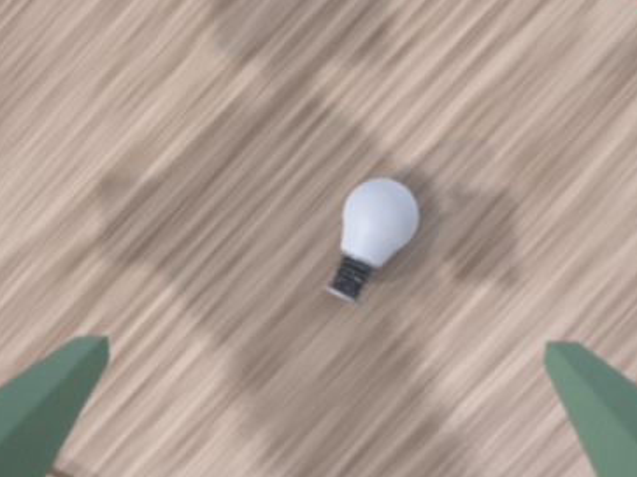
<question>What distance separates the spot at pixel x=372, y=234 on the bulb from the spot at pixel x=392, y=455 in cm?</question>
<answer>6.5</answer>
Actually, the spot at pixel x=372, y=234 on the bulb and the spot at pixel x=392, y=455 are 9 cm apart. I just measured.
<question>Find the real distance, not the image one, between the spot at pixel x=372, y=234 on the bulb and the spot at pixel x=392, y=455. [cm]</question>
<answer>9</answer>
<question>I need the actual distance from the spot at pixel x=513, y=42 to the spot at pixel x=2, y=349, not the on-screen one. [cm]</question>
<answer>25.7</answer>
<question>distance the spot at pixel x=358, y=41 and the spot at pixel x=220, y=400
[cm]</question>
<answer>16.4</answer>
